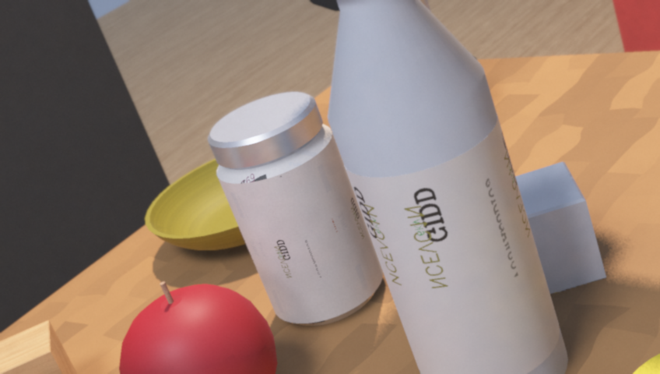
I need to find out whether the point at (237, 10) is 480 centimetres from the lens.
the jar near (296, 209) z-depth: 50.3 centimetres.
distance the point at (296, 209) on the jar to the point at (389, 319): 7.3 centimetres.
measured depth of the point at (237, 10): 487.2 centimetres.
